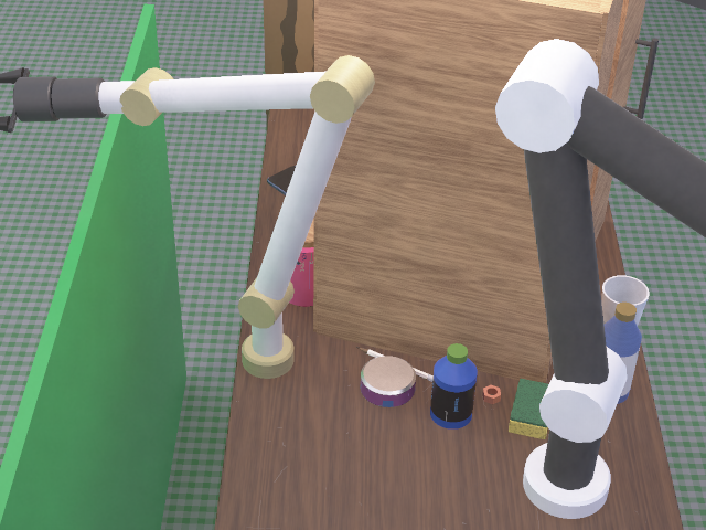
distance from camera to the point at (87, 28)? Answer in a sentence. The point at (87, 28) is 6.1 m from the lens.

It's 6.1 m away.

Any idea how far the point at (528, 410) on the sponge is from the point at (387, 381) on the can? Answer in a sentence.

I get 0.3 m.

